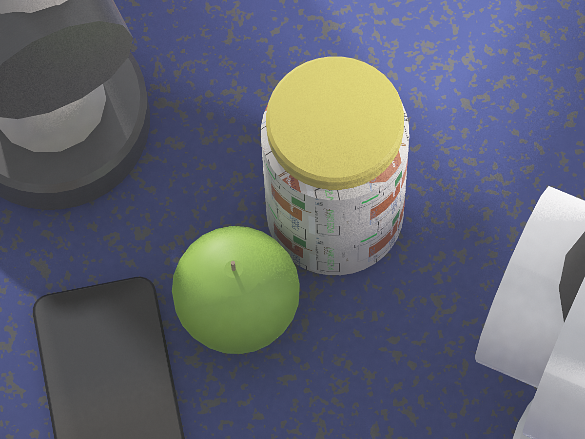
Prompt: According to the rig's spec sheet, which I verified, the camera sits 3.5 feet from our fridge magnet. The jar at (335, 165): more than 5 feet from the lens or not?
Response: no

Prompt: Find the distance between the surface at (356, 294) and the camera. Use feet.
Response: 5

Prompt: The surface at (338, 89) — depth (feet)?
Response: 4

